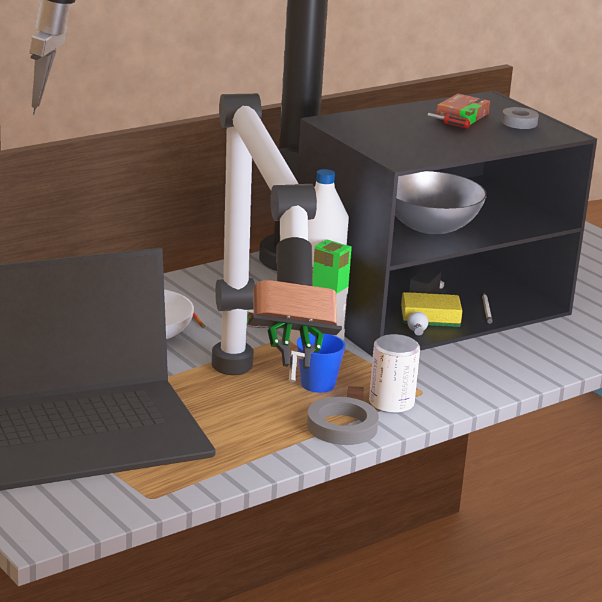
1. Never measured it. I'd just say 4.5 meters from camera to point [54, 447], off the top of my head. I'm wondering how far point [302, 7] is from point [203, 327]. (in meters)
0.6 meters.
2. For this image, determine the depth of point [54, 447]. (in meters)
2.41 meters.
